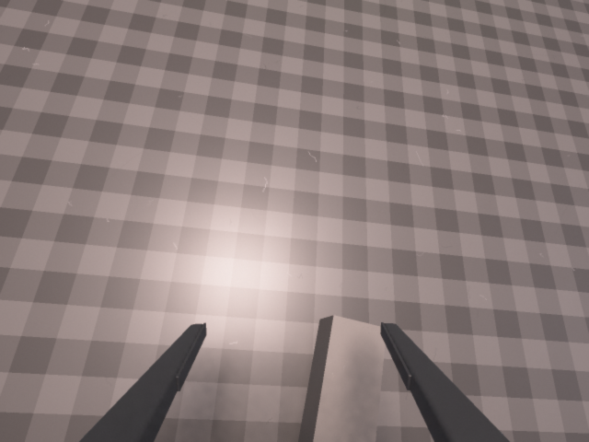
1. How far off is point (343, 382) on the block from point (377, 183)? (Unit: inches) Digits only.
6.6
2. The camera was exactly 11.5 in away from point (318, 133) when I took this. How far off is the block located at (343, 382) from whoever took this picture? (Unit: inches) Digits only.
7.3
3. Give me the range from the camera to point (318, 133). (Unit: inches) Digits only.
11.5
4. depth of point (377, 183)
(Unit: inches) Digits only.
11.1
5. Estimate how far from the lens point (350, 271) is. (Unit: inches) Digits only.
9.9
